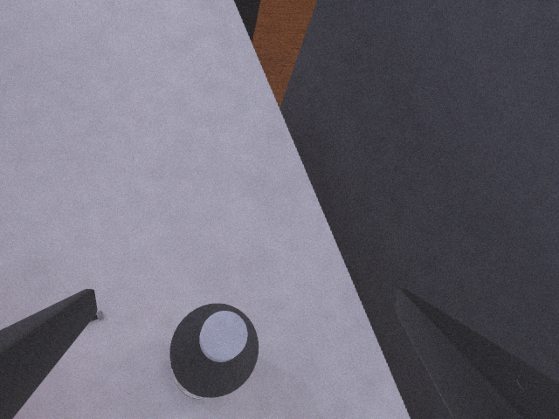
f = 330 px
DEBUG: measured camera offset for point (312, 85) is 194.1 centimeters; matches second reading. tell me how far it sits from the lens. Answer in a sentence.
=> The camera is 194.1 centimeters from point (312, 85).
